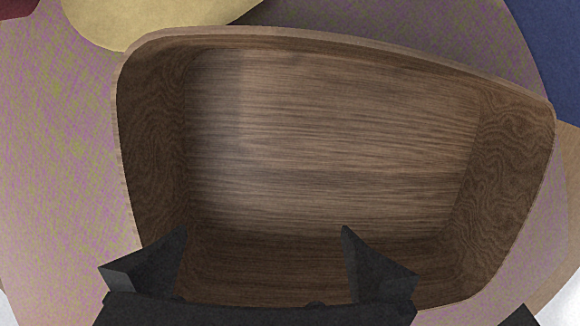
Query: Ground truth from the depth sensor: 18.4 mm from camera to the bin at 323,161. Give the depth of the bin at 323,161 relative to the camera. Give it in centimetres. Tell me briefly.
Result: 18.4 mm can't be right. It looks like about 18.4 centimetres.
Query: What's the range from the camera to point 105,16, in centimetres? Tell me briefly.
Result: The camera is 12.5 centimetres from point 105,16.
